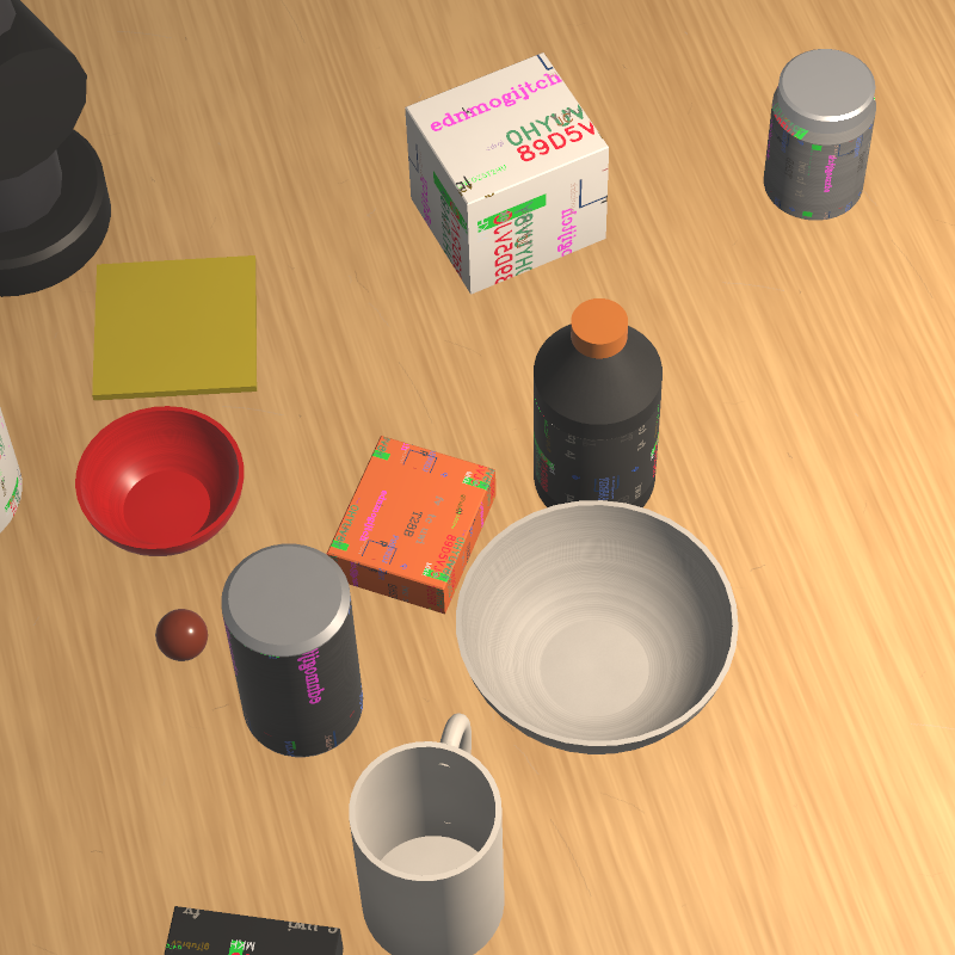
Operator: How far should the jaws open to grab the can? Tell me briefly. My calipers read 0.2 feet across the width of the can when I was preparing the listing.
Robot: According to the information above, 0.2 feet.
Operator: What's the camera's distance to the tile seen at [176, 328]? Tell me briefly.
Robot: 4.9 feet from the camera.
